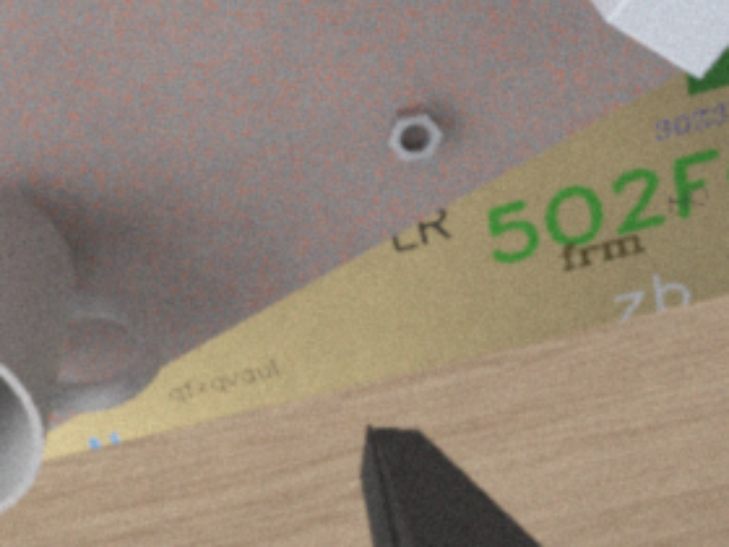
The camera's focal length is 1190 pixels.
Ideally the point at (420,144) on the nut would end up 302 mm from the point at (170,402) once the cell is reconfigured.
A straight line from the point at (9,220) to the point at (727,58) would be 248 mm long.
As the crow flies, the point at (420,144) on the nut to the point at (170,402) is 148 mm.
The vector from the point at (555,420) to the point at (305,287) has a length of 1183 mm.
